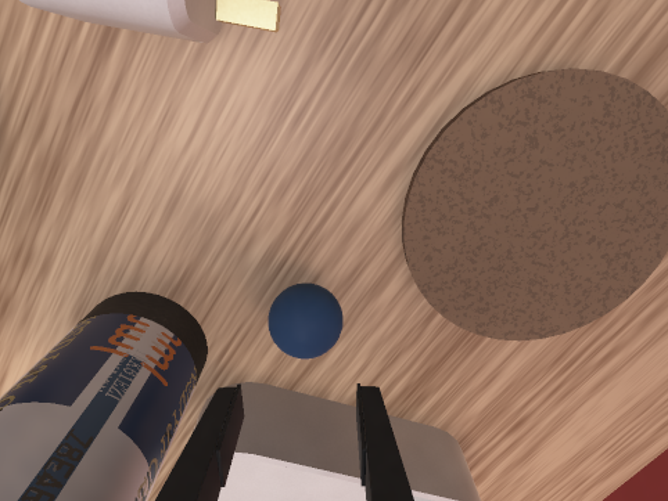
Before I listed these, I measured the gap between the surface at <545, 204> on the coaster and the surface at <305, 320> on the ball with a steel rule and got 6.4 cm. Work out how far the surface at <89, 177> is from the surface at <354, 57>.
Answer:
Roughly 6.7 cm
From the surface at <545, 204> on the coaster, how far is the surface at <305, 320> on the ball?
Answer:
6.4 cm
